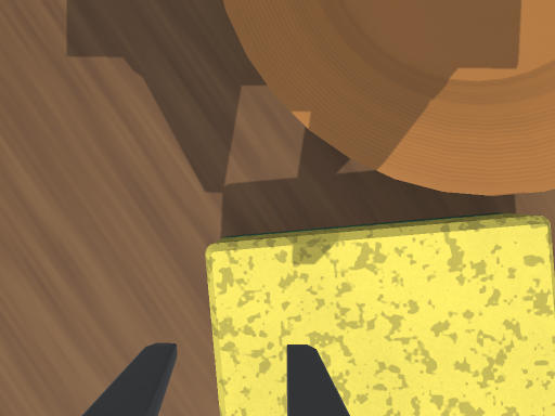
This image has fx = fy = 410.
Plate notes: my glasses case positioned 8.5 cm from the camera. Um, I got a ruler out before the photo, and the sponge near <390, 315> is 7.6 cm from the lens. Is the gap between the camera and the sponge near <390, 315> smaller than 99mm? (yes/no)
yes
